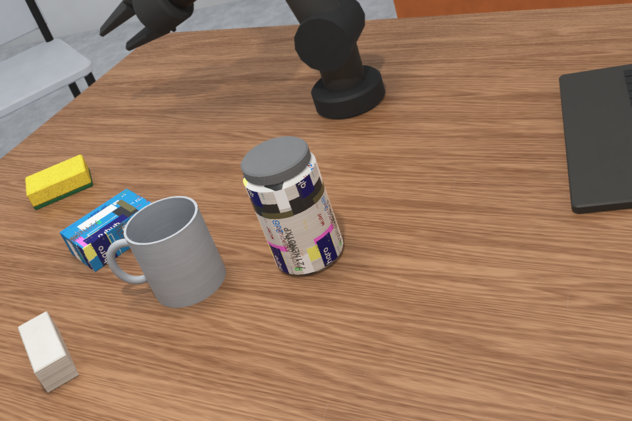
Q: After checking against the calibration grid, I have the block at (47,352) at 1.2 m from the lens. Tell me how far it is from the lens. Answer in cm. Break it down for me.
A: Depth ≈ 120.0 cm, as given
There's nothing to calculate: the depth is 120.0 cm.
